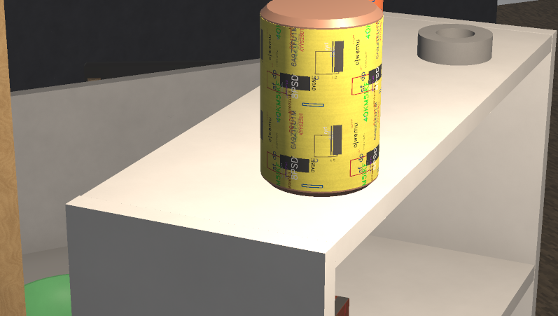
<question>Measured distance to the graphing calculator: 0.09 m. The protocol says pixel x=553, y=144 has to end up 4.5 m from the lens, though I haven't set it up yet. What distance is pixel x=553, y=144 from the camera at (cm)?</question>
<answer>479.8</answer>
